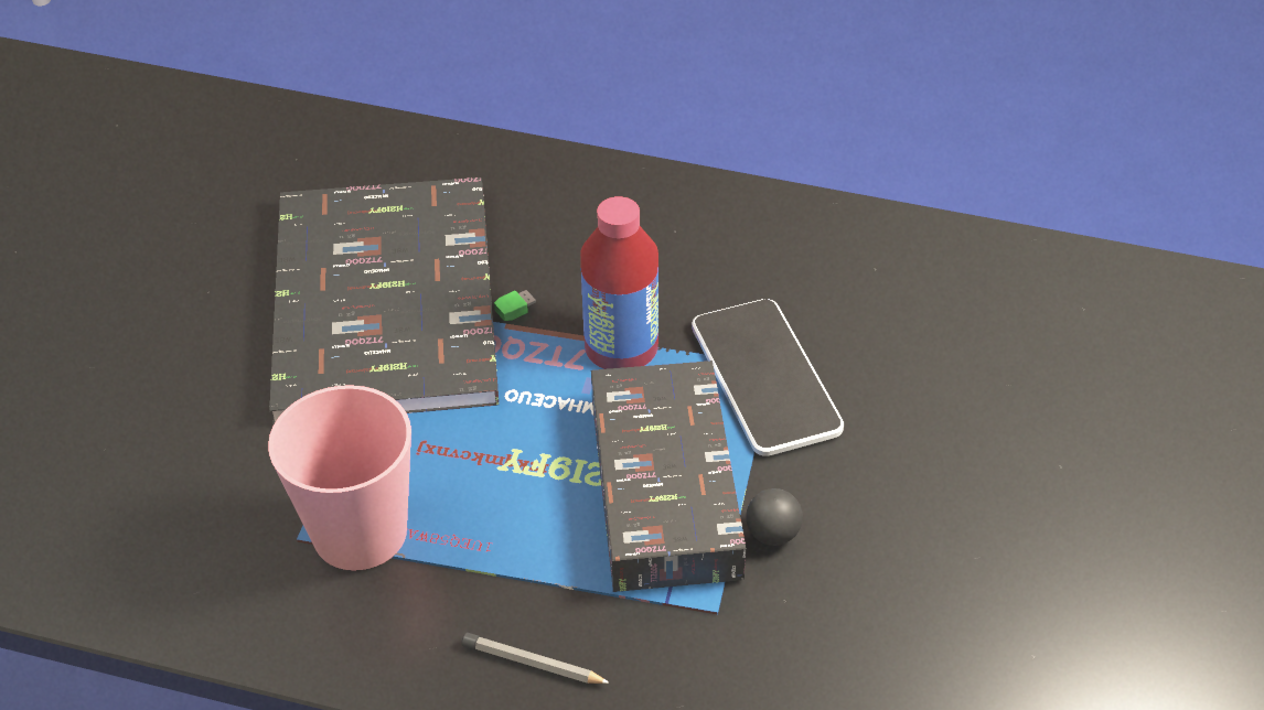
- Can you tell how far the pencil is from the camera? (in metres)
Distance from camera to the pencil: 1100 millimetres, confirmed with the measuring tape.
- 1.1 metres
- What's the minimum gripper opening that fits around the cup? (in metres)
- ~0.089 metres
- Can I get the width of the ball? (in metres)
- ~0.038 metres
